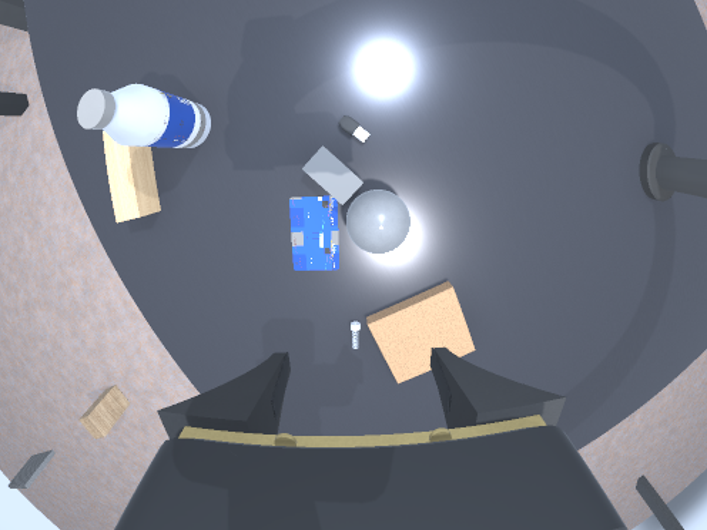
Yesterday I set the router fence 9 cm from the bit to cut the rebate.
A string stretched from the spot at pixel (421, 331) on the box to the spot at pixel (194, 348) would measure 31 cm.
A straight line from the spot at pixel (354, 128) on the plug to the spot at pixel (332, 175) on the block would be 6 cm long.
